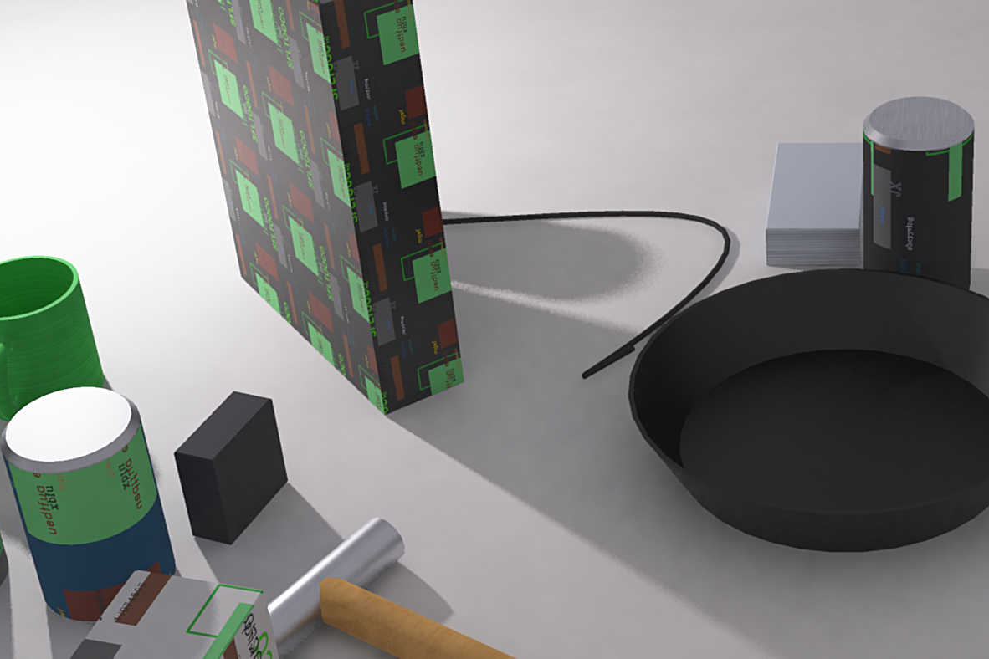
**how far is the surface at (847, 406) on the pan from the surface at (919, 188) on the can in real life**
Approx. 14 cm.

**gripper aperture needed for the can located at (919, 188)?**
Approx. 7 cm.

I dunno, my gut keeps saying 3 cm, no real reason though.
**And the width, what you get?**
Approx. 7 cm.

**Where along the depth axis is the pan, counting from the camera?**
Approx. 120 cm.

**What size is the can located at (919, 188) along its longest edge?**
Approx. 11 cm.

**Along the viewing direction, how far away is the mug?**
Approx. 125 cm.

